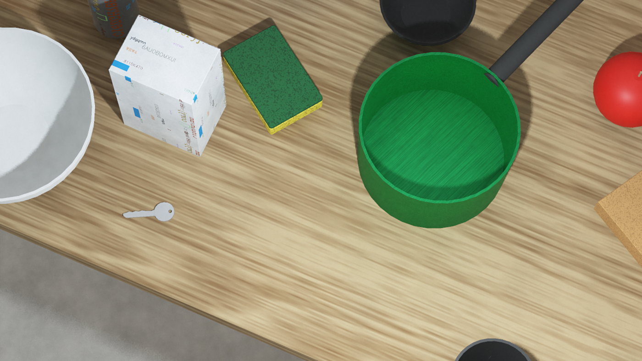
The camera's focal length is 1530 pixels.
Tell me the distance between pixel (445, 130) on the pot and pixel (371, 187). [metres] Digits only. 0.12
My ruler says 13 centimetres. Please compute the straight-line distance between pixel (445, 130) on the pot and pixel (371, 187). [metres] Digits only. 0.13
